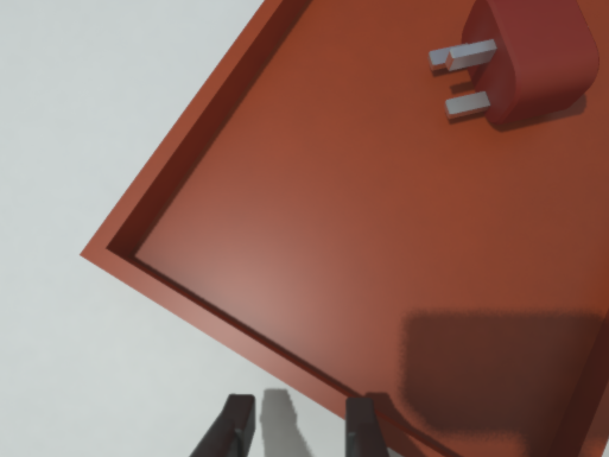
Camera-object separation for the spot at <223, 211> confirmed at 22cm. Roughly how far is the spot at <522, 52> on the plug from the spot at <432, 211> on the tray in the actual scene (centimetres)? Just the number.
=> 8
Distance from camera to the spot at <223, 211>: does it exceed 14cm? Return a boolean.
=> True
